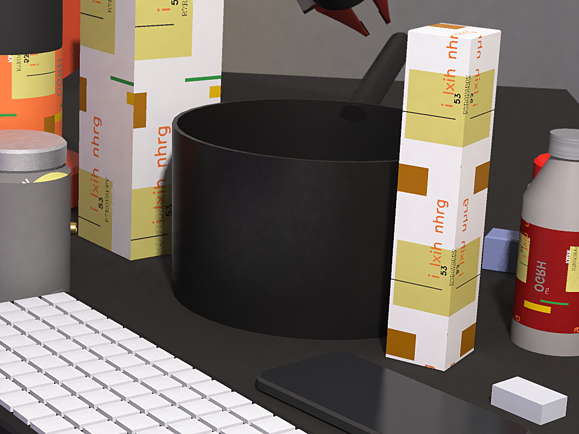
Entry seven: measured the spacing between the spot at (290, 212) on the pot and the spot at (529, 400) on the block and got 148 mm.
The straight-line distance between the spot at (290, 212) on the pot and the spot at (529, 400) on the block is 148 mm.
